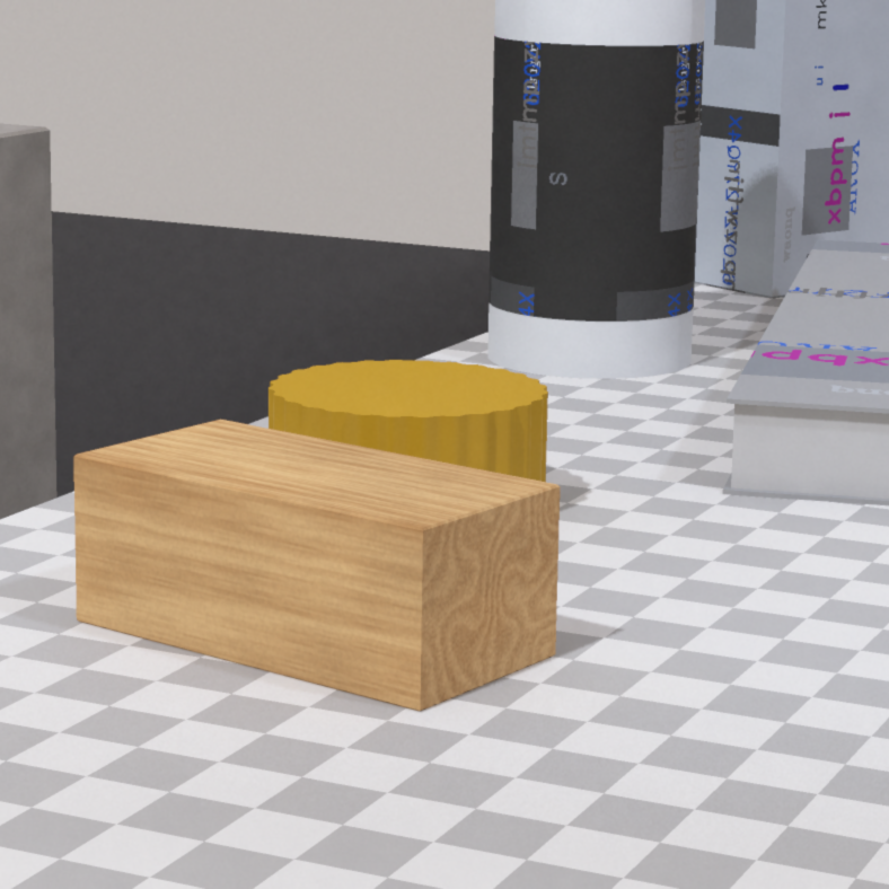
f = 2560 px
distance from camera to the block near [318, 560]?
40.9 cm
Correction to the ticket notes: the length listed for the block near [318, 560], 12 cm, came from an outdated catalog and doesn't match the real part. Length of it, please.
8.5 cm
